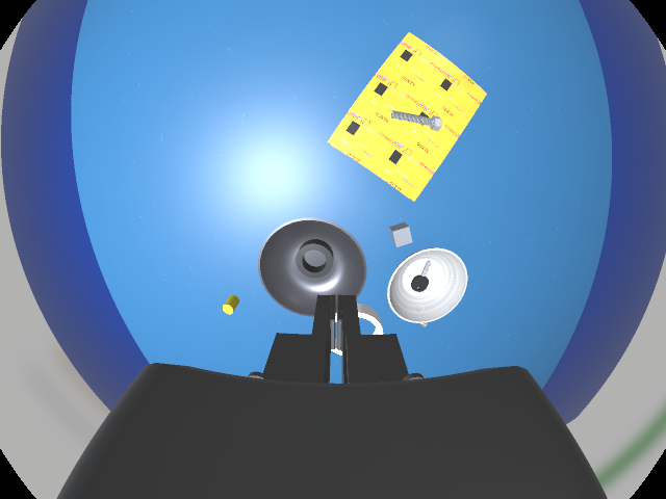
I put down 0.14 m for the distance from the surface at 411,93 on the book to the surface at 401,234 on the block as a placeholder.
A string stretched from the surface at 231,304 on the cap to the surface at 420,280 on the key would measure 0.285 m.
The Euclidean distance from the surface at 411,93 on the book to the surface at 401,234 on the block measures 0.174 m.
